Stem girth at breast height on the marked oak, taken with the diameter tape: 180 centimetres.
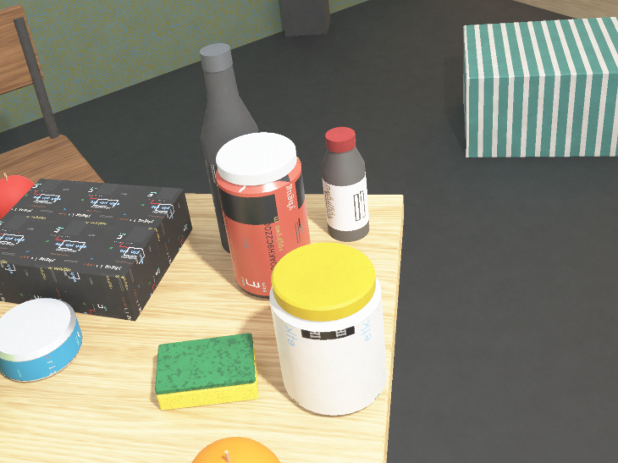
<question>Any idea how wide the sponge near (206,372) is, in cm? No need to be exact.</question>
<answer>6 centimetres</answer>
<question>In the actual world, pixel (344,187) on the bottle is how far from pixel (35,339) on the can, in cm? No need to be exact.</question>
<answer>34 centimetres</answer>
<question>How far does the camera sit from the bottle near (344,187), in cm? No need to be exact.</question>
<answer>78 centimetres</answer>
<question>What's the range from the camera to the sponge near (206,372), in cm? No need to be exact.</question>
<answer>66 centimetres</answer>
